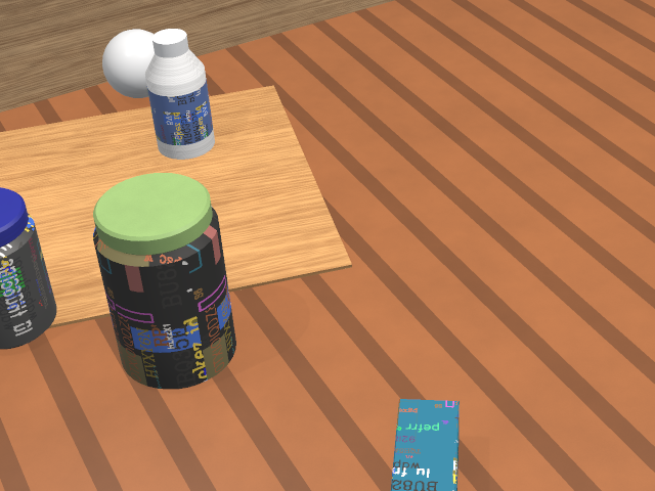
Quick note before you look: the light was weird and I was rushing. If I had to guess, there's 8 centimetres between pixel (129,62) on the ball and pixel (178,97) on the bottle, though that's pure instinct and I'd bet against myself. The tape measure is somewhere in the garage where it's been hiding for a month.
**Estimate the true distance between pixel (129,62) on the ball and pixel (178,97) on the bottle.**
About 11.3 centimetres.

